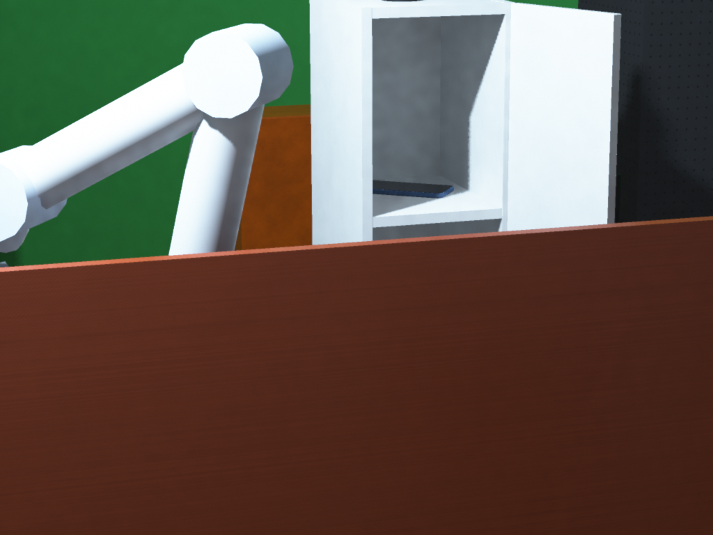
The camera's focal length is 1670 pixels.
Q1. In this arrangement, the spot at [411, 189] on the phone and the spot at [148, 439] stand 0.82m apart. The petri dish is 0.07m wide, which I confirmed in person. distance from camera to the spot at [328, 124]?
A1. About 2.63m

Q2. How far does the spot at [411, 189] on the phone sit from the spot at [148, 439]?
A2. 0.82m

